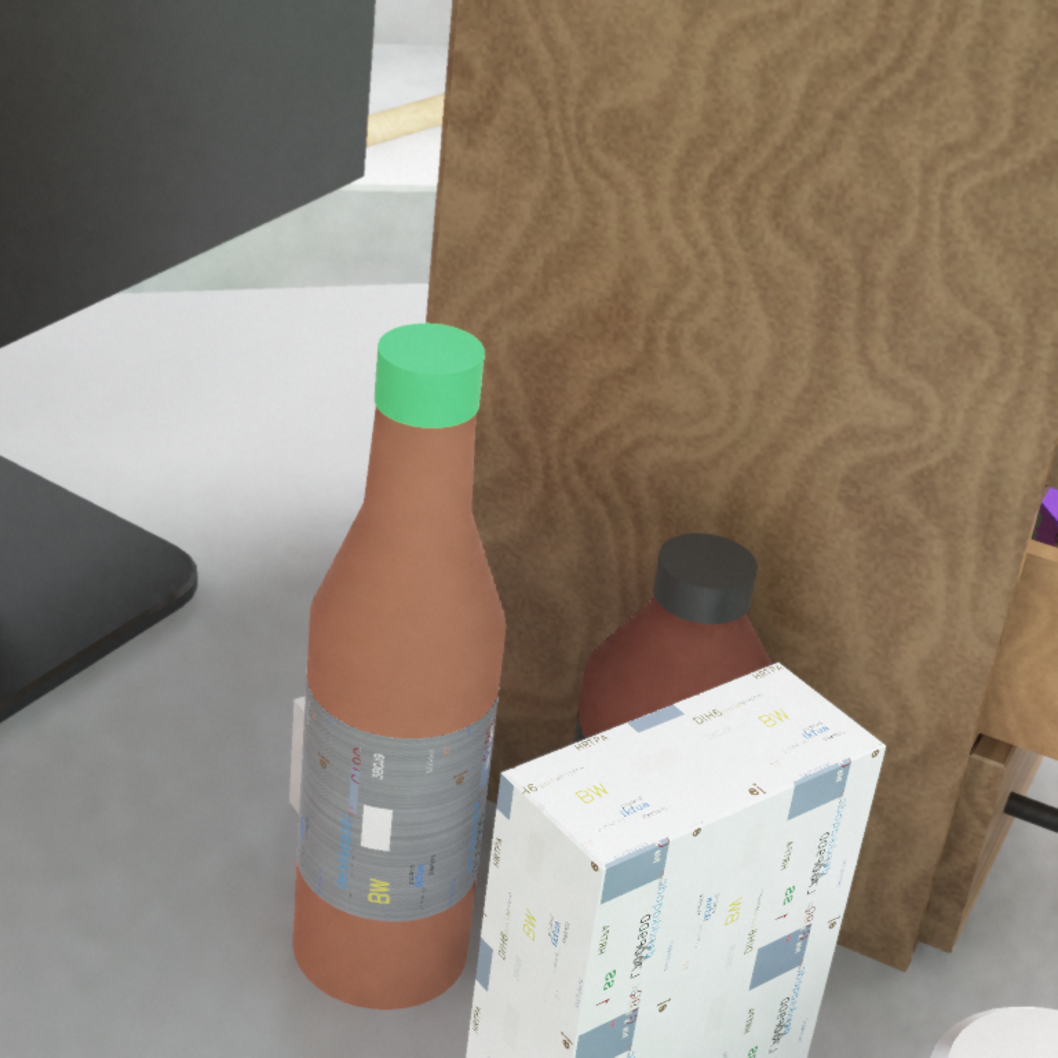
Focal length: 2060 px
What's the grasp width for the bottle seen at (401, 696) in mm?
59
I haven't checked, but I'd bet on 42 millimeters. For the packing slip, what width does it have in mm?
59
